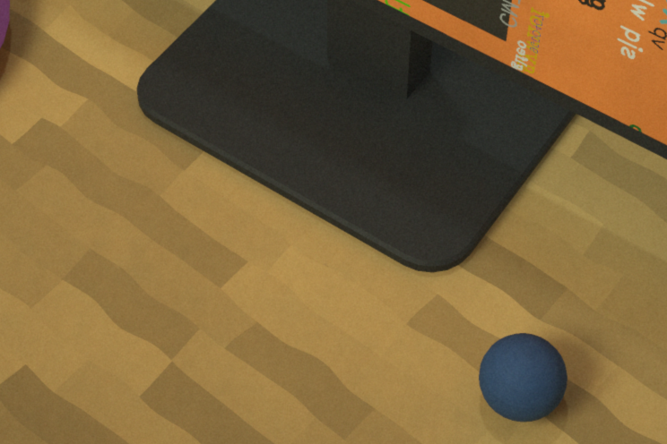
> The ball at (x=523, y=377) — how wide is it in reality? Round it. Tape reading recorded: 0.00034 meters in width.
0.00034 meters can't be right. It looks like about 0.04 meters.
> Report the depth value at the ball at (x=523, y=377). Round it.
0.69 meters.
